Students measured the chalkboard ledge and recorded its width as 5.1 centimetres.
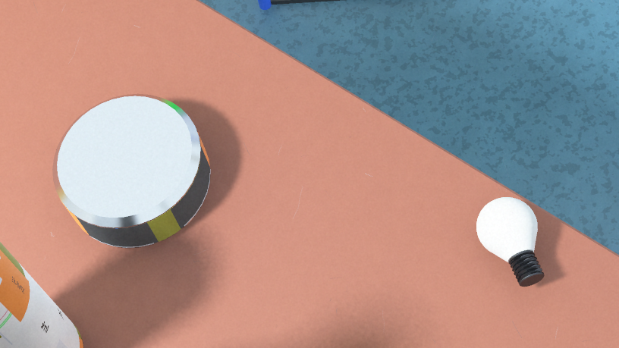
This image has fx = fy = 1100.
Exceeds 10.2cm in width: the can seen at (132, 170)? no
